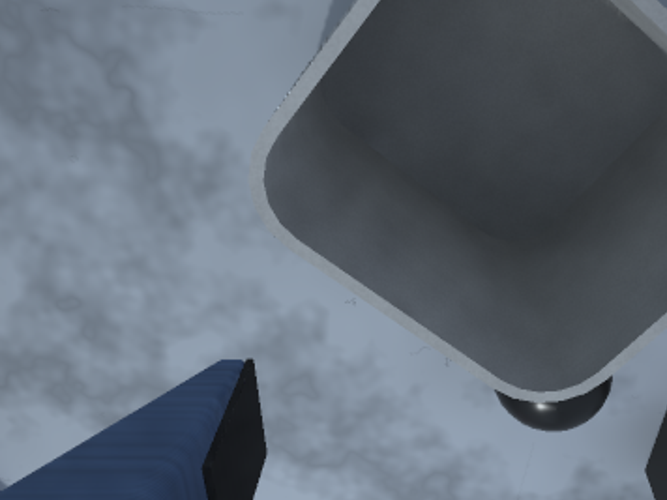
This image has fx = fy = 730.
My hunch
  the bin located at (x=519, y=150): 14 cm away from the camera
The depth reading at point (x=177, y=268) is 26.7 cm.
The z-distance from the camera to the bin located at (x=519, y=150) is 22.6 cm.
